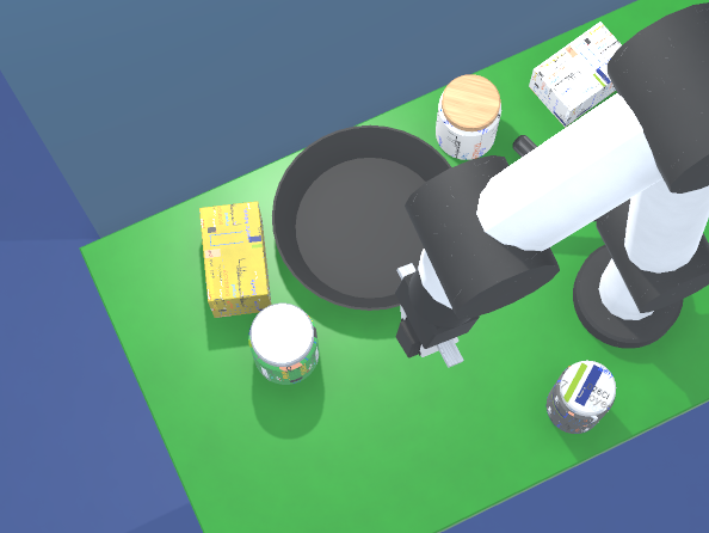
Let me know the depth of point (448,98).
The camera is separated from point (448,98) by 1.61 metres.
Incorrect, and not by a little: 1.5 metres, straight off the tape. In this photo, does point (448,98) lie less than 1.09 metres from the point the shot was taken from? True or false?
False
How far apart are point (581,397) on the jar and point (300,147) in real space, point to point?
The Euclidean distance from point (581,397) on the jar to point (300,147) measures 1.2 metres.
